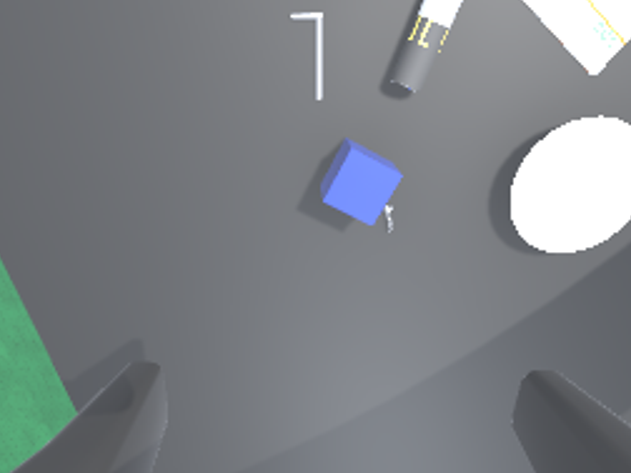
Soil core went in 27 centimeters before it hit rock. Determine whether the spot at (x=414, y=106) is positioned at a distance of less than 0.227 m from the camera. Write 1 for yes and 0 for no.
0
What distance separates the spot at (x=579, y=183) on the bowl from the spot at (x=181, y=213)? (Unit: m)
0.292
